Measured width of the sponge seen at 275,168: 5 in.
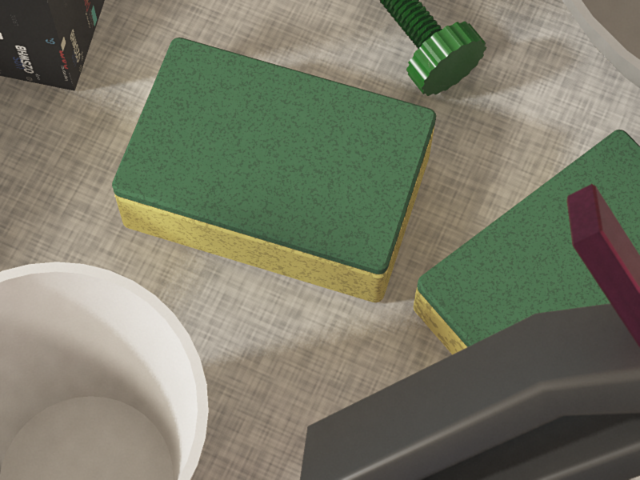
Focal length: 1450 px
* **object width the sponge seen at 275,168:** 5 in.
